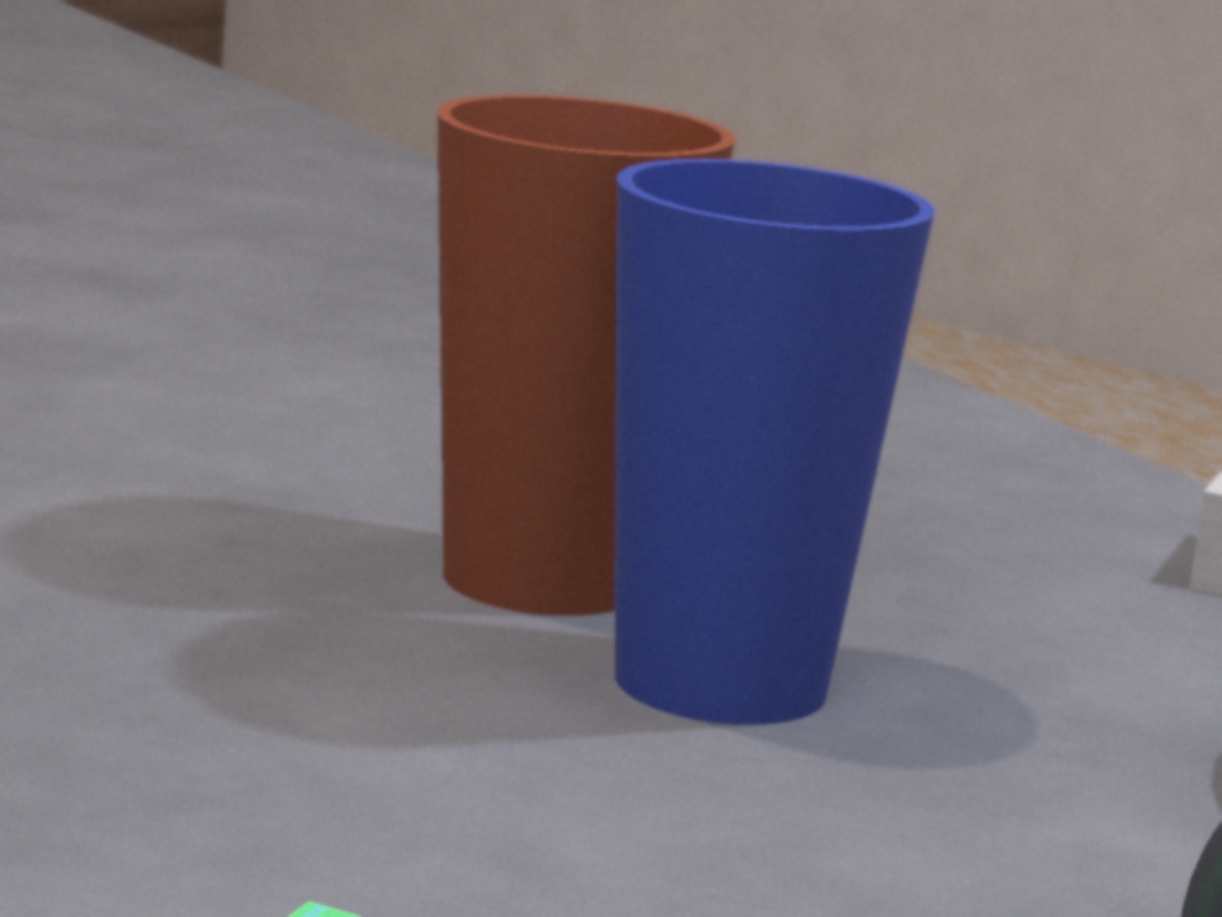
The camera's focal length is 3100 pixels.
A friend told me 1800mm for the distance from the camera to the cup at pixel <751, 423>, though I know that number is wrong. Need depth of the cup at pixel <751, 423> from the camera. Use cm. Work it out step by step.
Actual size ~ 5.5 cm
Edge pixels: (617, 441), (883, 443)
Size in pixels = sqrt((883 - 617)**2 + (443 - 441)**2) = 266 px
Distance from the camera = focal length * actual size / size in pixels = 3100 * 5.5 / 266 = 64.1 cm
